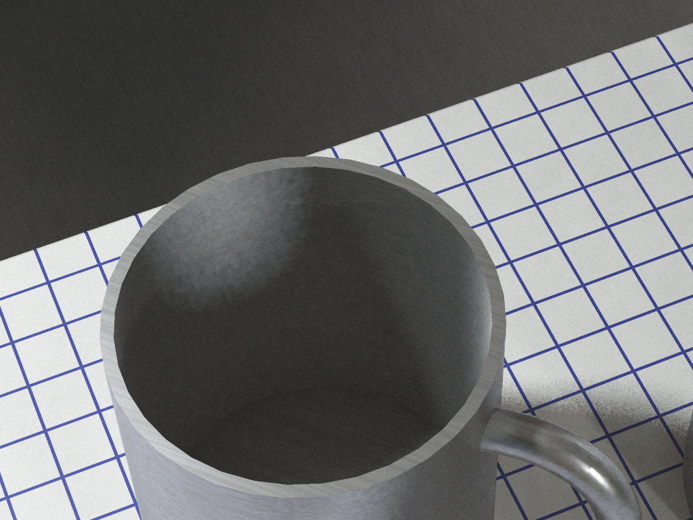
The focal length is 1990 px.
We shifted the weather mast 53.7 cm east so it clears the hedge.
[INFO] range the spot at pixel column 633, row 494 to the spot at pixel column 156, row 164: 107.8 cm
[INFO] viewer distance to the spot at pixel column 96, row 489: 51.5 cm
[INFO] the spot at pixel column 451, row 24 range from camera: 155 cm
